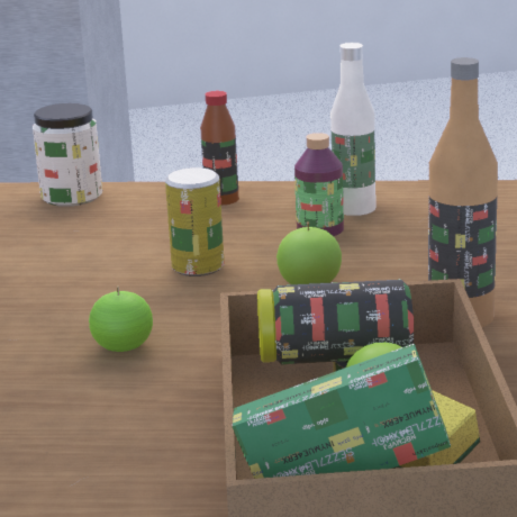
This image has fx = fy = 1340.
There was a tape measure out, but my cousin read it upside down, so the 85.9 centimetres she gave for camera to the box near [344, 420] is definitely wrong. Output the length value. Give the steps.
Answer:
Depth ≈ 111.3 cm
Edges: (248, 461), (433, 395)
Span in the image = √((433 − 248)² + (461 − 395)²) = 196 px
Actual span = depth × span in the image ÷ focal length = 111.3 × 196 ÷ 1340 = 16.3 cm
